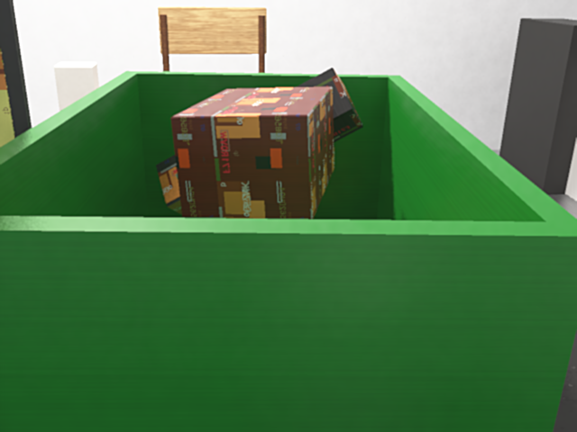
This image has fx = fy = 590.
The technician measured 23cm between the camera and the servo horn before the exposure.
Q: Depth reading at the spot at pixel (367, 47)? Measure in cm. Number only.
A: 325.9
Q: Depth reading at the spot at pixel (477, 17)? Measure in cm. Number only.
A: 330.6
